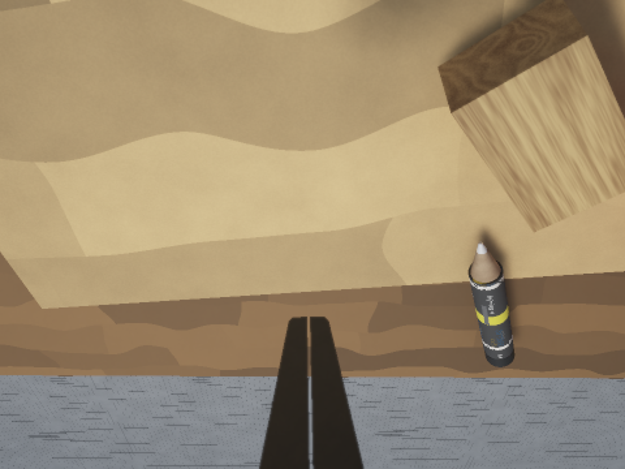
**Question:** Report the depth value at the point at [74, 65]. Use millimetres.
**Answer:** 191

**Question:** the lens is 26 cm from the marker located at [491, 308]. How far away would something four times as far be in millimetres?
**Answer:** 1040

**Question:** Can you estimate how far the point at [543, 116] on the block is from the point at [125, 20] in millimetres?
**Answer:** 132

